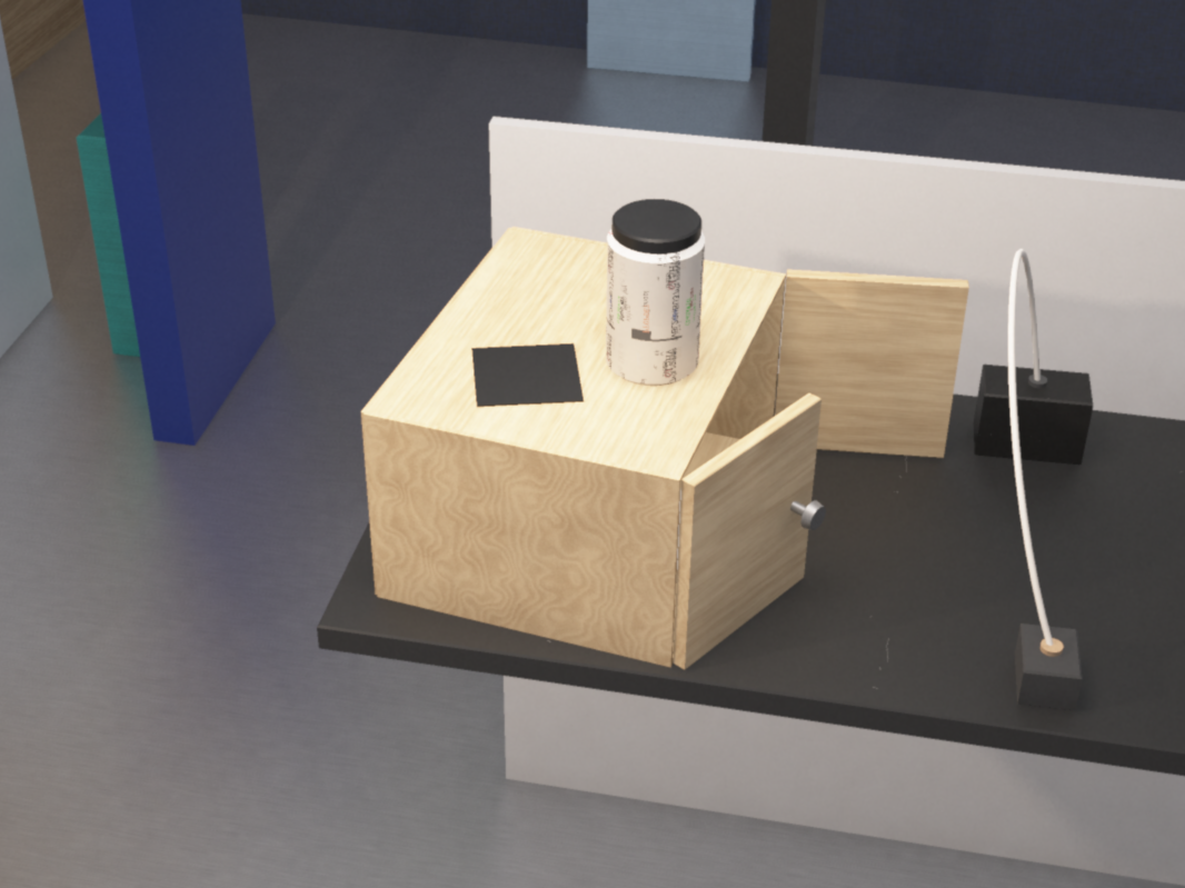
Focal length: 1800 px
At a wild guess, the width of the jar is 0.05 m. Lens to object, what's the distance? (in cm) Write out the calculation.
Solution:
Actual size ≈ 8.4 cm
Edge pixels: (607, 291), (702, 293)
Size in the image = sqrt((702 - 607)^2 + (293 - 291)^2) = 95 px
Depth = focal length * actual size / size in the image = 1800 * 8.4 / 95 = 159.2 cm
